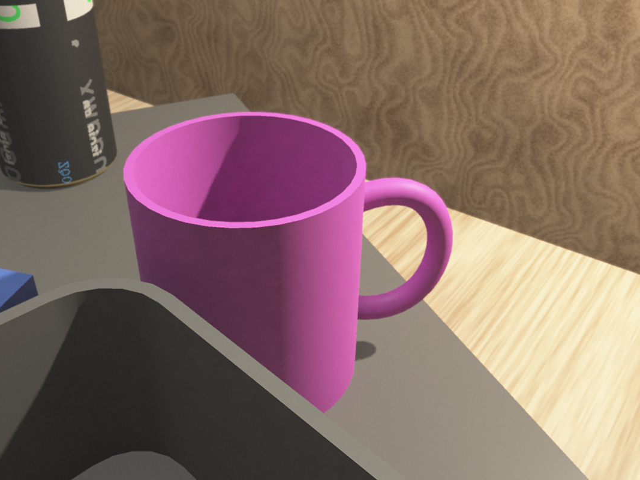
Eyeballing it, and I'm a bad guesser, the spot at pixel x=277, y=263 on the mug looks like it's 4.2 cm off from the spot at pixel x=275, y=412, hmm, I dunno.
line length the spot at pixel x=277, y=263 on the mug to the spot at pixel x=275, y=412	5.4 cm
